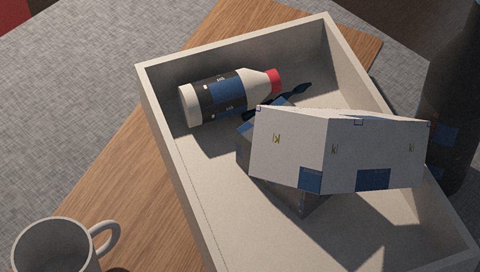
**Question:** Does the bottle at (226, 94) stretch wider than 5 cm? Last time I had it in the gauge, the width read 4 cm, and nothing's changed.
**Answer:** No

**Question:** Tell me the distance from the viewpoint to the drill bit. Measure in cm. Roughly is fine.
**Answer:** 78 cm

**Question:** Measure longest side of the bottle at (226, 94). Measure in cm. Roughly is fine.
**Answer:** 10 cm

